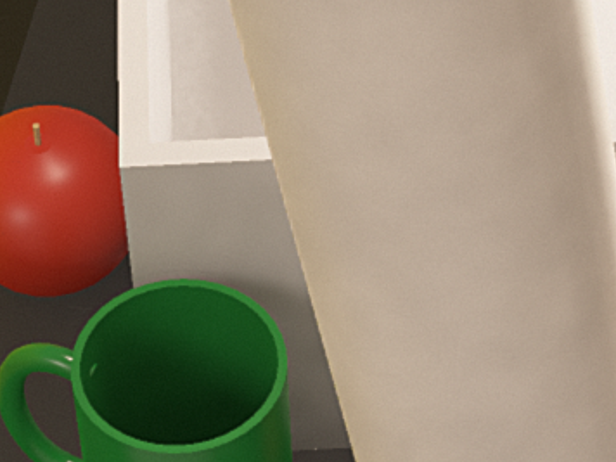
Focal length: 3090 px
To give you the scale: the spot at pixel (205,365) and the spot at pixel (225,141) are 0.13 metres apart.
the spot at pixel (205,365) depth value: 1.38 metres
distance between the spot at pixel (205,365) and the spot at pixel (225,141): 0.13 metres
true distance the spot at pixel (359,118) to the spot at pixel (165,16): 0.69 metres
